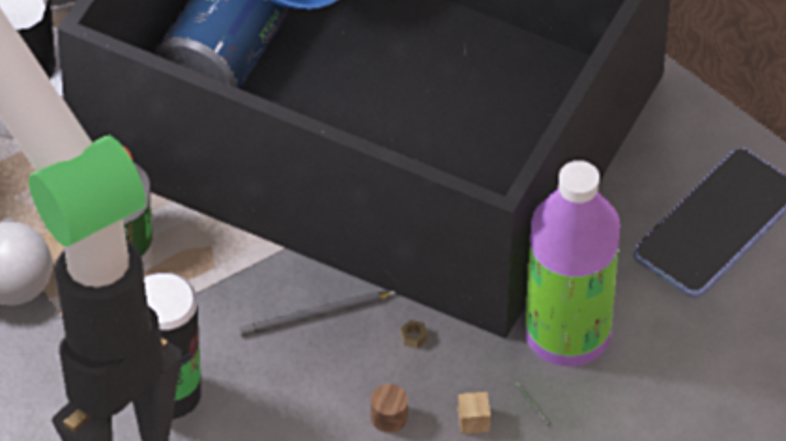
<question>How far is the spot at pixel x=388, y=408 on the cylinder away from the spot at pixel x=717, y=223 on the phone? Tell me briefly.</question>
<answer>roughly 0.33m</answer>
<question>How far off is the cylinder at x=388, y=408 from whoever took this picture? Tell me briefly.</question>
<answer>Looks like 3.77m.</answer>
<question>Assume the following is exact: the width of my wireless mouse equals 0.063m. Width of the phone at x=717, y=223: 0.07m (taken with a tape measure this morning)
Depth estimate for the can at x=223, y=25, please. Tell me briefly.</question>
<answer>It's 4m away.</answer>
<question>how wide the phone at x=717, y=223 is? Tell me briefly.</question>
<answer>0.07m, as you mentioned.</answer>
